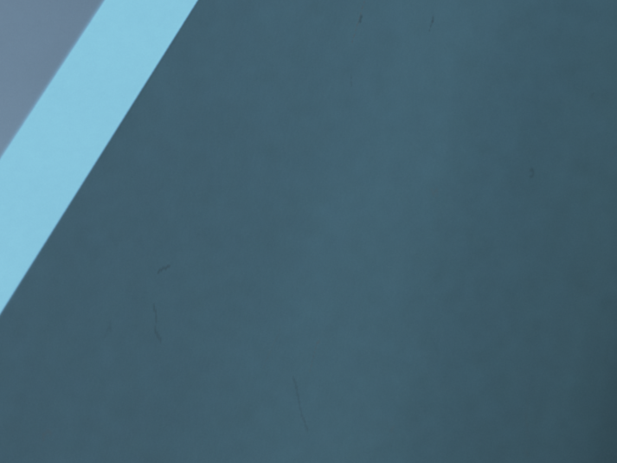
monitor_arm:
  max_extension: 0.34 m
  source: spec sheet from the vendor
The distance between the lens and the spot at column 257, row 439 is 0.401 m.
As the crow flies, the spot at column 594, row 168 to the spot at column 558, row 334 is 0.024 m.
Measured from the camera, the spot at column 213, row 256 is 0.372 m away.
